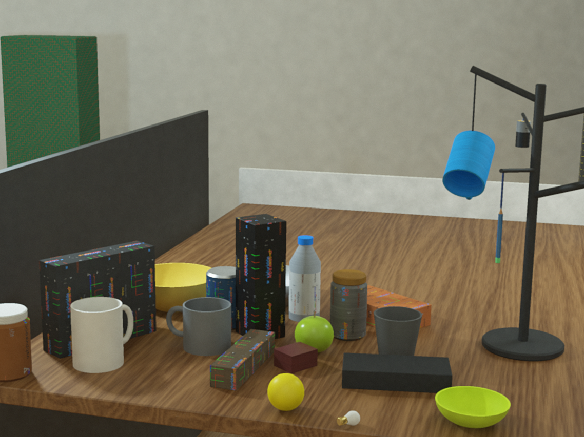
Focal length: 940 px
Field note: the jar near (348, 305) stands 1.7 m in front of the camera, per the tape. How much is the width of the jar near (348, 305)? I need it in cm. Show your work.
Depth ≈ 170.0 cm (as stated)
Edge pixels: (330, 304), (366, 305)
Apparent size = sqrt((366 - 330)^2 + (305 - 304)^2) = 36 px
Real size = depth * apparent size / focal length = 170.0 * 36 / 940 = 6.5 cm
